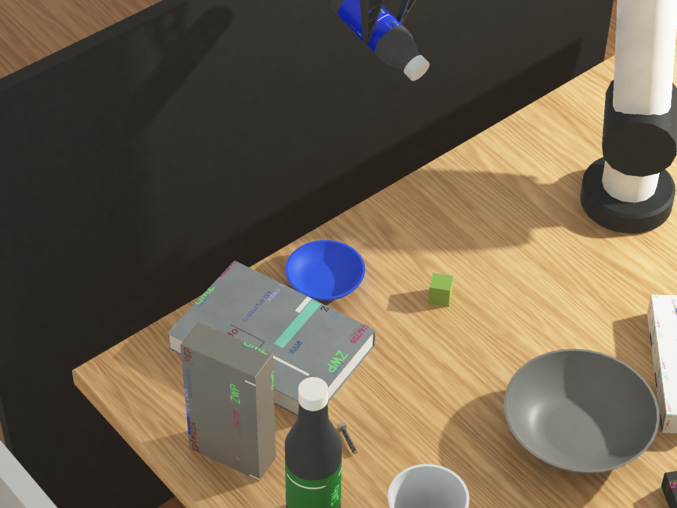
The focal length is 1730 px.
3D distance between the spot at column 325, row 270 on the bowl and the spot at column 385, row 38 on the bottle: 1 ft
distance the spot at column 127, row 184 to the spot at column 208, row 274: 1 ft
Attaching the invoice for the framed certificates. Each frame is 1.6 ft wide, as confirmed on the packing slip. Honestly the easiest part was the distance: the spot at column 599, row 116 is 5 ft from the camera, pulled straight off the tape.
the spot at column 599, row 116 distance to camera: 5 ft
